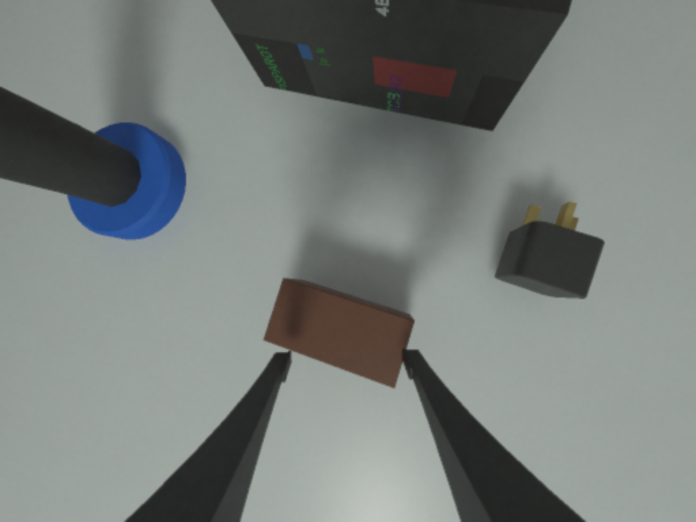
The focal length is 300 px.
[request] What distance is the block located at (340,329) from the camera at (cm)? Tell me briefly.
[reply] About 16.4 cm.
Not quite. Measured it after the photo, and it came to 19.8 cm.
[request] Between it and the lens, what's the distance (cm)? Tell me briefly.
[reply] 19.8 cm, as you mentioned.
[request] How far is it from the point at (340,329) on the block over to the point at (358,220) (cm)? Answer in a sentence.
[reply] I get 10.1 cm.
